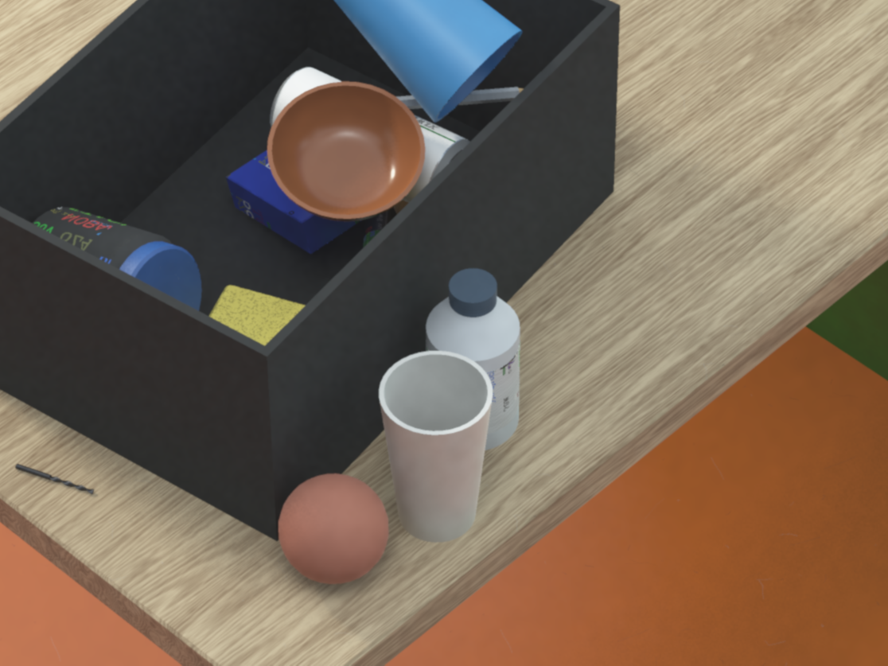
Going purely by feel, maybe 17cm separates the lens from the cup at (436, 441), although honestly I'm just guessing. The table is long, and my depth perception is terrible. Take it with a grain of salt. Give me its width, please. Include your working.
Depth ~ 251.7 cm
Edges: (386, 439), (484, 453)
Size in the image = sqrt((484 - 386)**2 + (453 - 439)**2) = 99 px
Focal length ~ 4110 px
Physical size = depth * size in the image / focal length = 251.7 * 99 / 4110 = 6.1 cm
